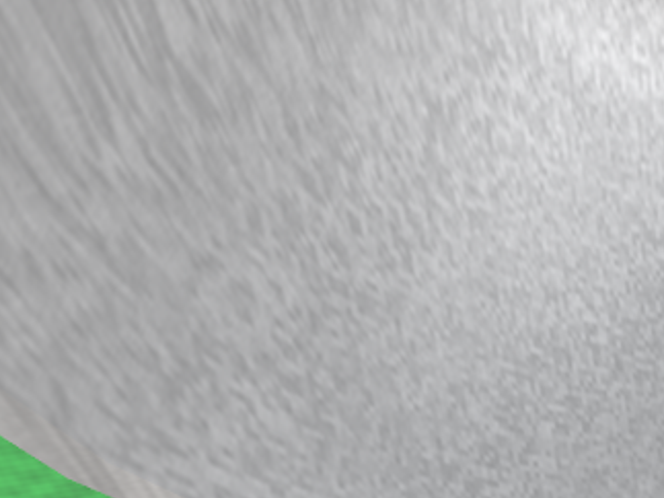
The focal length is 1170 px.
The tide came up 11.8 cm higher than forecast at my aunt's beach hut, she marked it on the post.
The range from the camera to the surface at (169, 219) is 7.9 cm.
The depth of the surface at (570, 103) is 10.5 cm.
